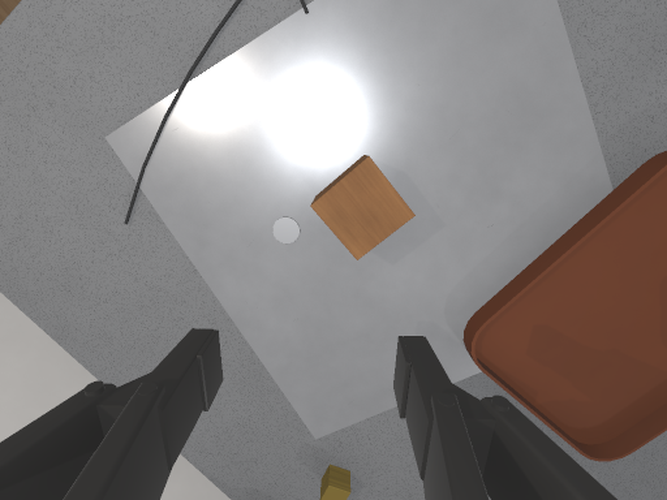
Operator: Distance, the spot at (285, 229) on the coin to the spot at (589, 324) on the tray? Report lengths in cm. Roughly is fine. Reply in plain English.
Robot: As the crow flies, the spot at (285, 229) on the coin to the spot at (589, 324) on the tray is 32 cm.
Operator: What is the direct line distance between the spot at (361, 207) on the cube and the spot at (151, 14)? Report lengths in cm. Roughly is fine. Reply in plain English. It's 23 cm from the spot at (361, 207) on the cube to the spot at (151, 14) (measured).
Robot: Going straight from the spot at (361, 207) on the cube to the spot at (151, 14) covers 23 cm.
